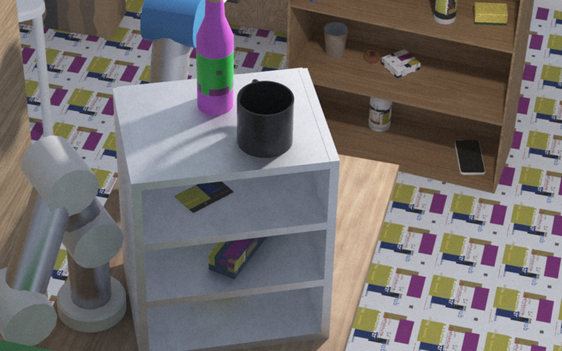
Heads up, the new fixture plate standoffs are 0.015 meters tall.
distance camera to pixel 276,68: 4.86 meters.
